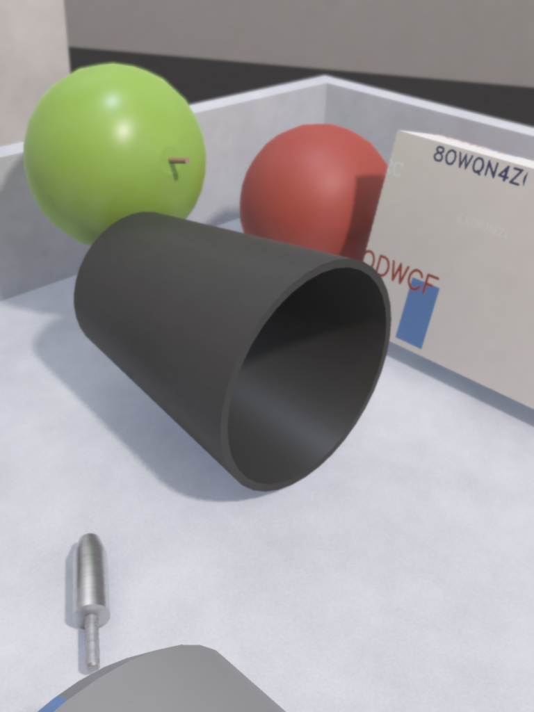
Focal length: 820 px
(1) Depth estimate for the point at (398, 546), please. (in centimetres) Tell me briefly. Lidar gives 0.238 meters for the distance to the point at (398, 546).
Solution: 23.8 cm from the camera.
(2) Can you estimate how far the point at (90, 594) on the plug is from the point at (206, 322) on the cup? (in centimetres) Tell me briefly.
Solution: Straight line: 7.7 cm.
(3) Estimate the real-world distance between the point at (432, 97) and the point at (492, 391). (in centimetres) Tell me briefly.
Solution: 267.6 cm
